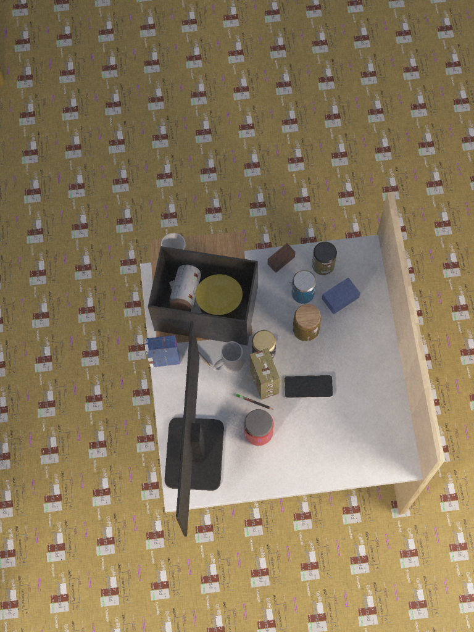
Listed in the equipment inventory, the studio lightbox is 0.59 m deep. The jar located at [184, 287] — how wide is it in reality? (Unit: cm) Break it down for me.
Depth ≈ 333.8 cm
Opposite edges: (173, 284), (196, 290)
Span in the image = sqrt((196 - 173)^2 + (290 - 284)^2) = 24 px
Focal length ≈ 1090 px
Physical span = depth * span in the image / focal length = 333.8 * 24 / 1090 = 7.3 cm
